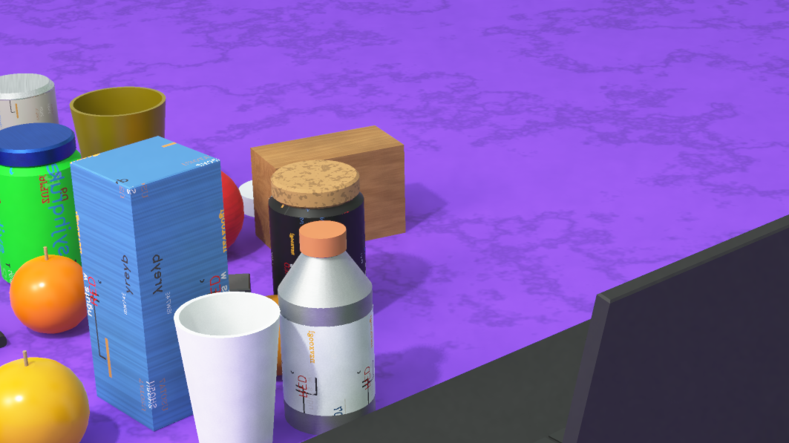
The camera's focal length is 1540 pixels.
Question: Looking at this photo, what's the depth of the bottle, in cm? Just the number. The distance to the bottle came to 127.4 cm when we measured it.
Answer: 127.4

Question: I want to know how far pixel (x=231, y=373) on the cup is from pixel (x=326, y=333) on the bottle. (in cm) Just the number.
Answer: 9.4

